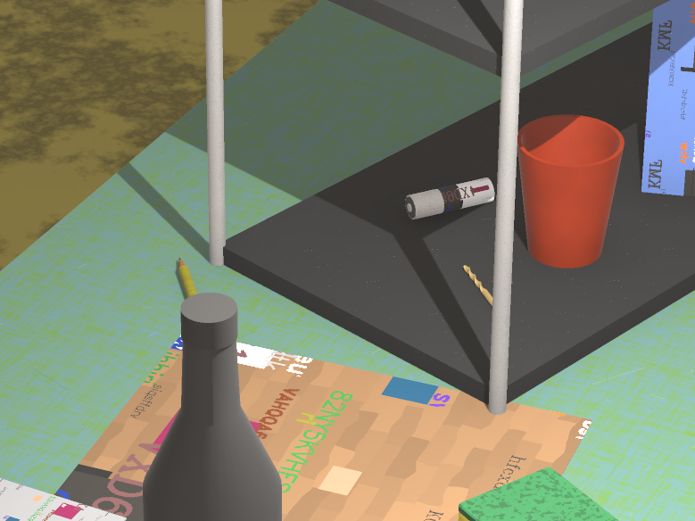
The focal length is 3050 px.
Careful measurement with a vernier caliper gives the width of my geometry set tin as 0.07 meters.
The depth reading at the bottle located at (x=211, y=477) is 1.63 meters.
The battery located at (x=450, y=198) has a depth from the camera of 2.24 meters.
